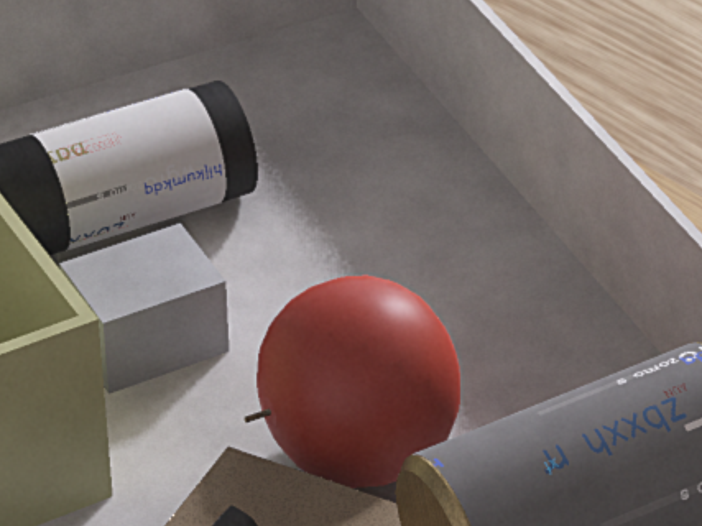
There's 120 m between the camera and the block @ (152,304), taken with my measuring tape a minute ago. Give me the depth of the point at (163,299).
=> 122.3 centimeters
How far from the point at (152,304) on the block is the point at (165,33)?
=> 21.7 centimeters
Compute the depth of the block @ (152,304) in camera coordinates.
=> About 122.1 centimeters, going by the photo. Is 120 m a typo?
